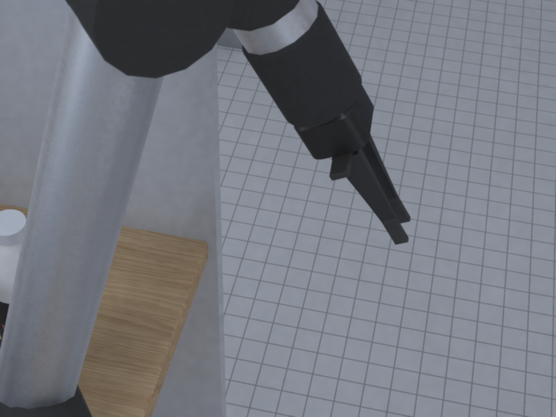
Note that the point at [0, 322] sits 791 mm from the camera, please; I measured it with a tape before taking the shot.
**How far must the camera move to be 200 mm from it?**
591 mm

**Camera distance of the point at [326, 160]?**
2112 mm

